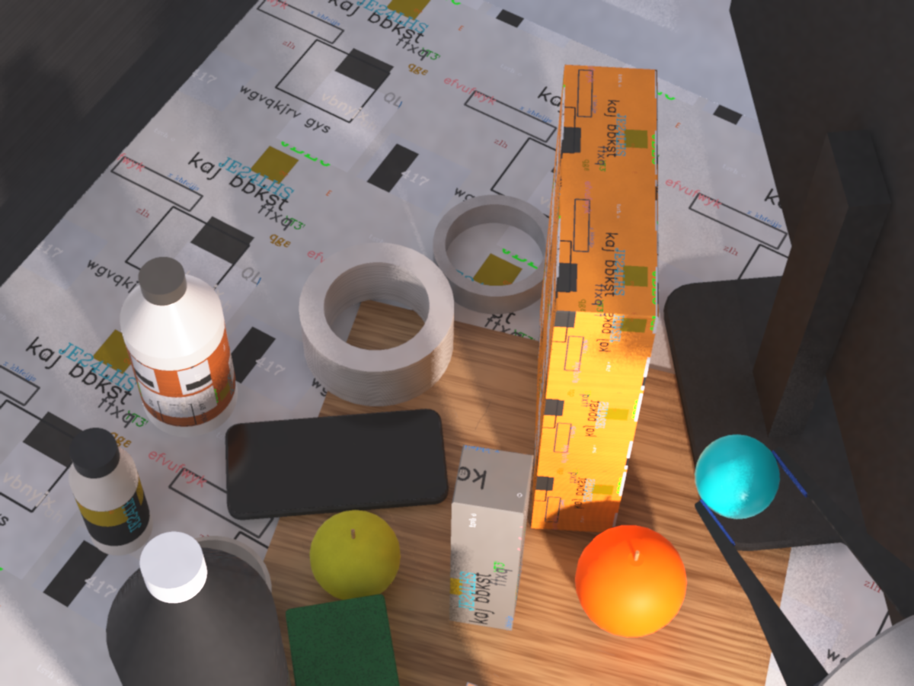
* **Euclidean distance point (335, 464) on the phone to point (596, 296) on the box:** 31cm
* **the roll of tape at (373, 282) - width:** 10.8cm
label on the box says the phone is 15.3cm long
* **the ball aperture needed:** 4.1cm
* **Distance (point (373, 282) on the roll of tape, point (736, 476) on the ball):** 46.2cm
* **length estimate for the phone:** 15.3cm
